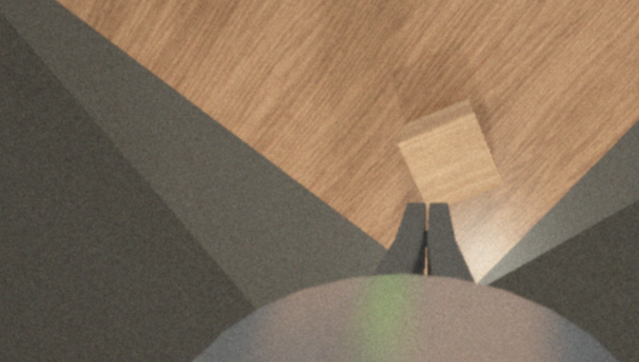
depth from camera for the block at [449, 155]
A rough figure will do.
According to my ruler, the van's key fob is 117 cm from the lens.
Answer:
24 cm
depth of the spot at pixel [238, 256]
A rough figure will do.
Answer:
37 cm
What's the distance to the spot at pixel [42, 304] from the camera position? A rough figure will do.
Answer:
149 cm
